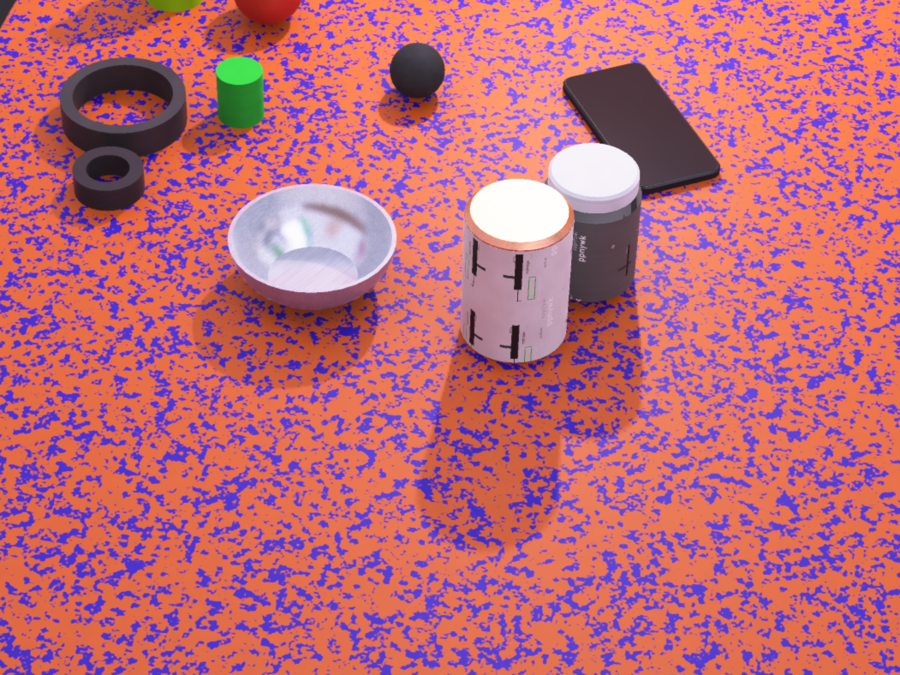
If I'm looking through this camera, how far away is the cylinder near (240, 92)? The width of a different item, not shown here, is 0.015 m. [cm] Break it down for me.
Actual span ≈ 3.5 cm
Edge pixels: (216, 93), (263, 91)
Span in the image = √((263 − 216)² + (93 − 91)²) = 47 px
Focal length ≈ 2590 px
Depth = focal length × actual span / span in the image = 2590 × 3.5 / 47 = 192.9 cm
